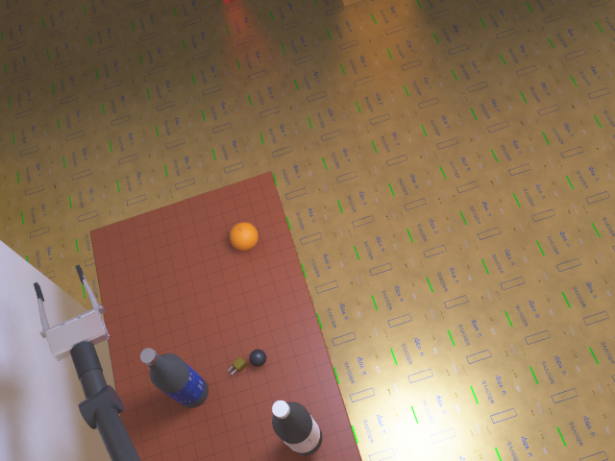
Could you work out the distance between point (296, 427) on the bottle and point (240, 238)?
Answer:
1.8 ft
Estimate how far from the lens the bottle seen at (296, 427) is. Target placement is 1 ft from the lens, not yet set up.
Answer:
4.5 ft
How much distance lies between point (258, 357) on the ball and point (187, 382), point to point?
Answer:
0.6 ft
